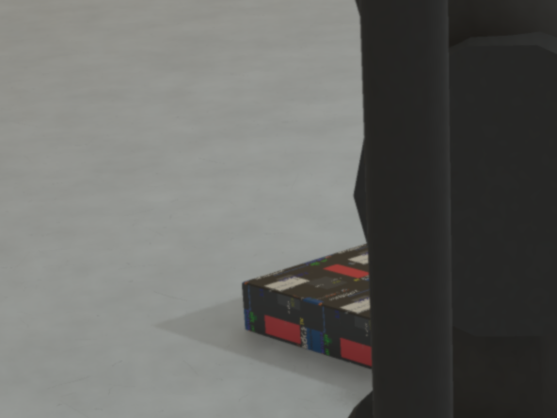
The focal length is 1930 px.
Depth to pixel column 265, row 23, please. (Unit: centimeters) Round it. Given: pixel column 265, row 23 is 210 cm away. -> 210 cm
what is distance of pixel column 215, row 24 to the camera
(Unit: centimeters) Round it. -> 211 cm
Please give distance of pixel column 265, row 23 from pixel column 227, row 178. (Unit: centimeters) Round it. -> 69 cm
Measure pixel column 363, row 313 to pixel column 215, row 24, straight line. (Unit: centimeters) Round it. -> 114 cm
